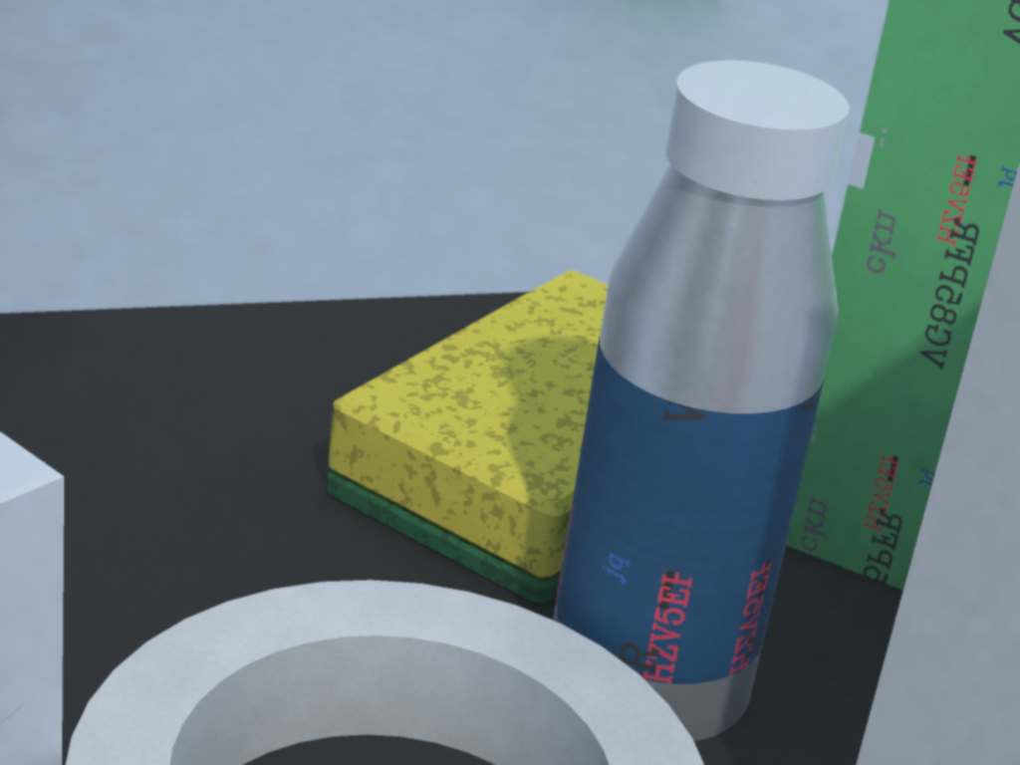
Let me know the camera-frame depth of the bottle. Around 35.2 centimetres.
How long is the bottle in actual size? I make the bottle about 11.8 centimetres.
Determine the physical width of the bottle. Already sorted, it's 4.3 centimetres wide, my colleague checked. 4.3 centimetres
